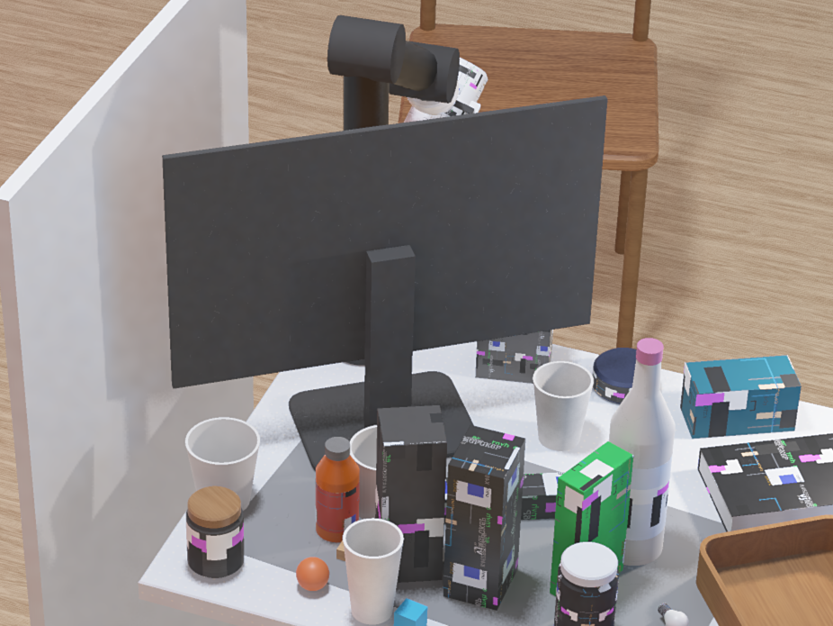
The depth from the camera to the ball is 2.98 m.
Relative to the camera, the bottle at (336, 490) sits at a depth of 3.03 m.
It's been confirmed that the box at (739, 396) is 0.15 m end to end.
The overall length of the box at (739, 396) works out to 0.15 m.
